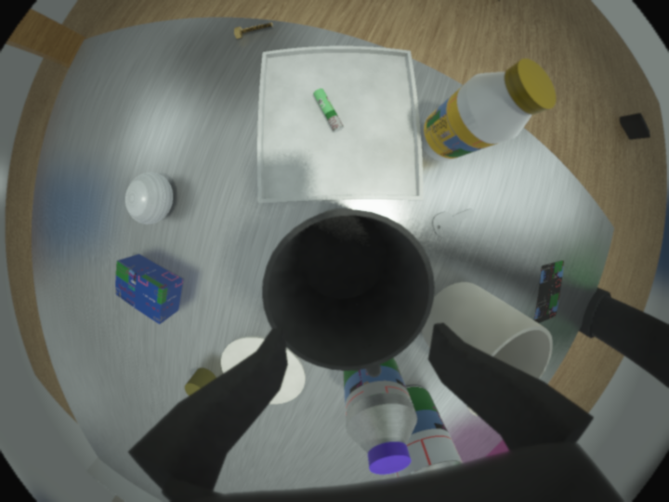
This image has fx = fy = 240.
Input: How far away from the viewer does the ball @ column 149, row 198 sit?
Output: about 16.9 cm
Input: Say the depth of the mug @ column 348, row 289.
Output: about 22.6 cm
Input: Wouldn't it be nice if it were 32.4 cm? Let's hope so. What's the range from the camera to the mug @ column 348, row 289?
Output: about 22.6 cm
